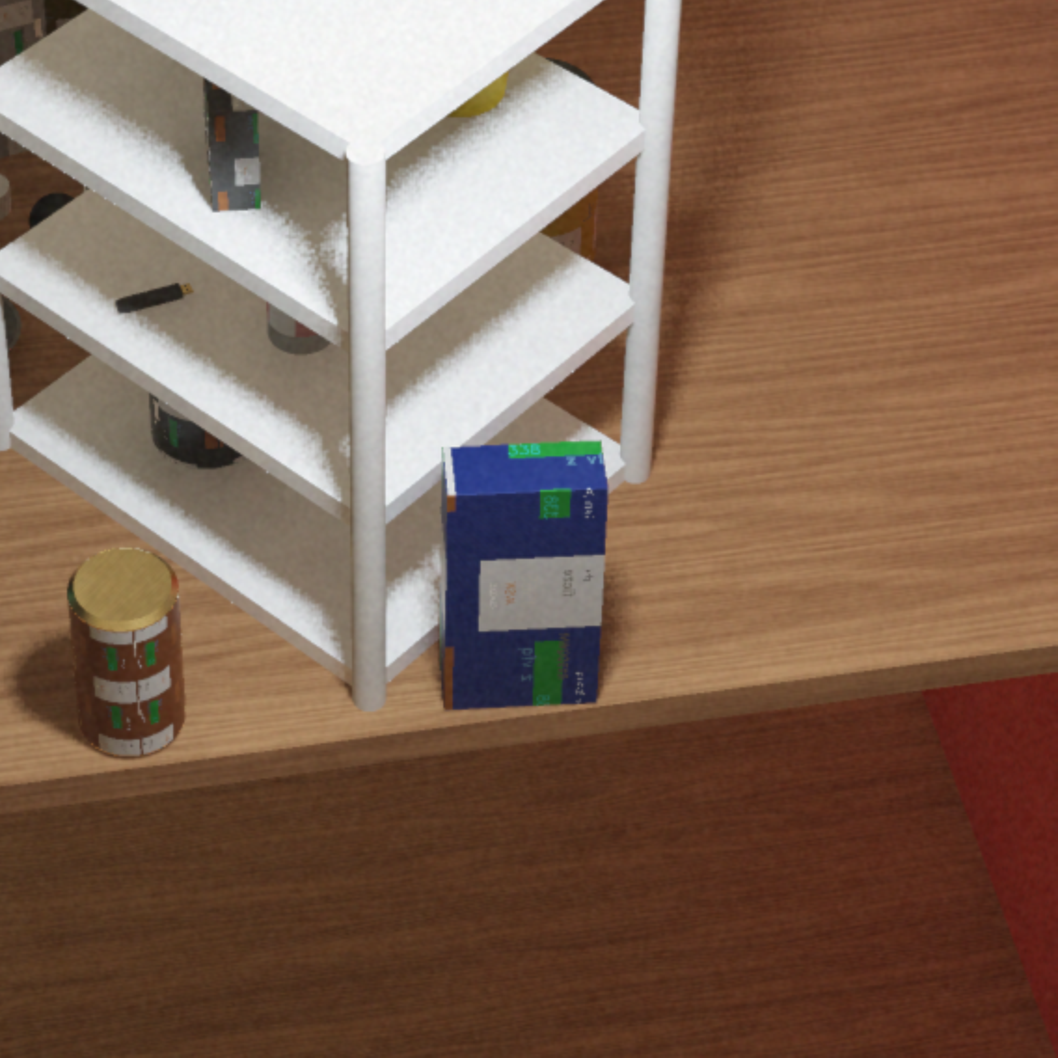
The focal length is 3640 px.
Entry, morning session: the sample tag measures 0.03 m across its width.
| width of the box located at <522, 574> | 0.1 m |
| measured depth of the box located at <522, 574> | 2.16 m |
